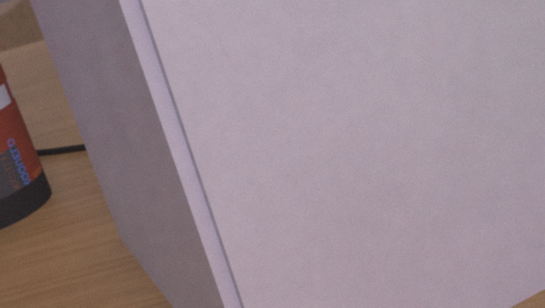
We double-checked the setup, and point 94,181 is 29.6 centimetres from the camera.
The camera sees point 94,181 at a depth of 29.6 centimetres.
